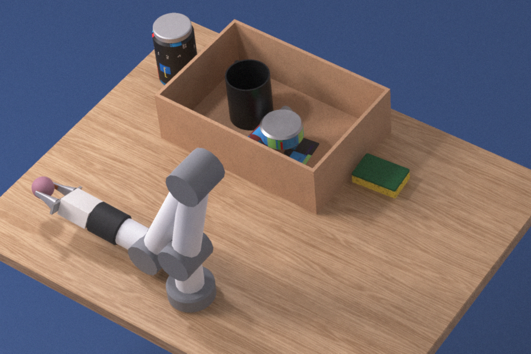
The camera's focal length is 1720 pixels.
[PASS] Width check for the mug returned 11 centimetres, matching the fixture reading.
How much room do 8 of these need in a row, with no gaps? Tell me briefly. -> That would be 88 centimetres.
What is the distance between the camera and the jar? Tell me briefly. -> Depth: 440 centimetres.
